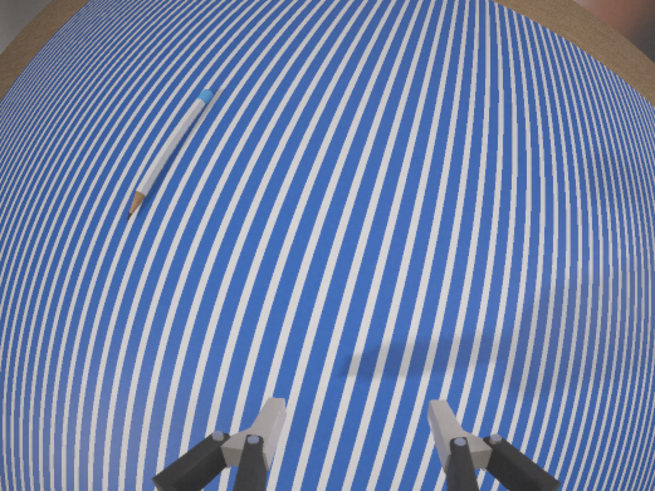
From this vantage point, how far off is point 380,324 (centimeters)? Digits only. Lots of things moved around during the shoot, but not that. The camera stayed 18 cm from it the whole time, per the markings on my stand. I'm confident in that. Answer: 18
